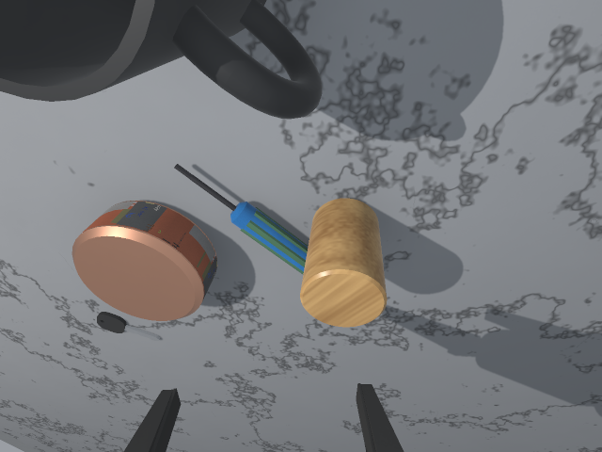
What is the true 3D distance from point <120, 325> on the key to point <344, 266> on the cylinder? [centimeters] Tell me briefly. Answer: Somewhere around 25.4 centimetres.
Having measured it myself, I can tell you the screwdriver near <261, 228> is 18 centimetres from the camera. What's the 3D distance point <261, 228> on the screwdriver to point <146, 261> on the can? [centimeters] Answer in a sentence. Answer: I get 6.8 centimetres.
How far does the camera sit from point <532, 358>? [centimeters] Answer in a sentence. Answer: It's 24.2 centimetres away.
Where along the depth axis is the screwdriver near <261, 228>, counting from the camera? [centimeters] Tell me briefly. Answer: 18 centimetres, as you mentioned.
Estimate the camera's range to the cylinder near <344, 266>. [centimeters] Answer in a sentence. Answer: That's 13.3 centimetres.
